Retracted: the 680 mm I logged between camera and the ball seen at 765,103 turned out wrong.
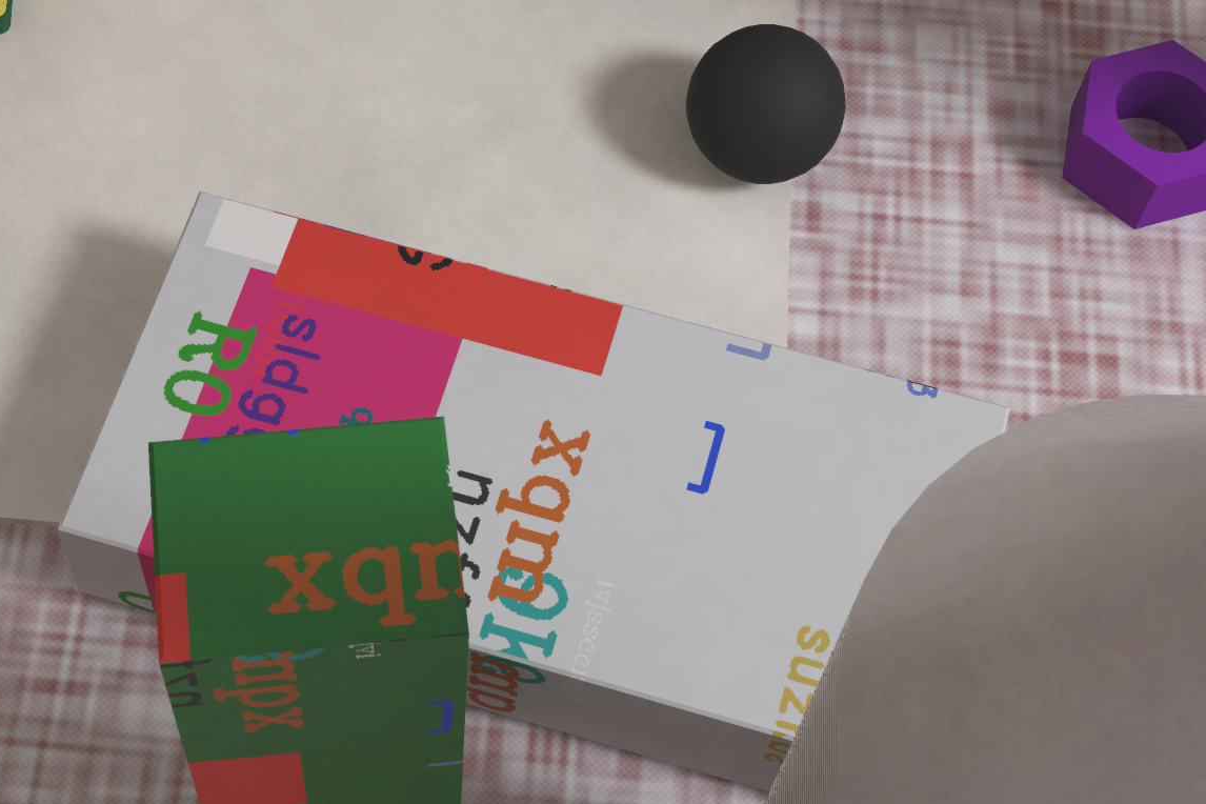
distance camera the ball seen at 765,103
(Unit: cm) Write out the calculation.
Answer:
True size ≈ 3.8 cm
Opposite edges: (686, 104), (845, 104)
Apparent size = 845 - 686 = 159 px
Focal length ≈ 2270 px
Depth = focal length · true size / apparent size = 2270 · 3.8 / 159 = 54.3 cm
